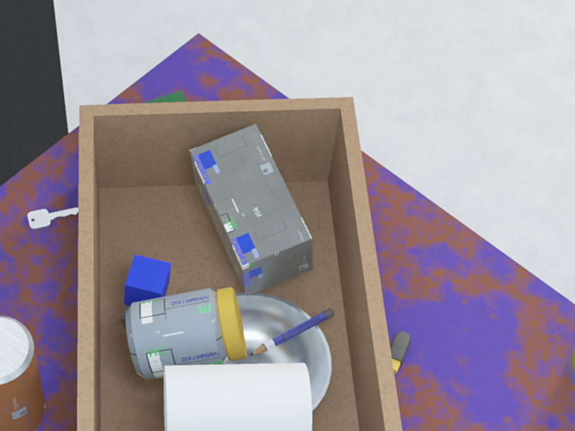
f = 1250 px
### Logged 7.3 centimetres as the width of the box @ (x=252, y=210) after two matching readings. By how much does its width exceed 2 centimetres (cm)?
5.3 centimetres

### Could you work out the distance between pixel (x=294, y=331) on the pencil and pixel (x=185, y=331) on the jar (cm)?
13.2 centimetres

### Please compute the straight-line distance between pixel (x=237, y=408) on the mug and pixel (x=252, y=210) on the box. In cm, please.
22.4 centimetres

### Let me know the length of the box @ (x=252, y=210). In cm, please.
14.3 centimetres

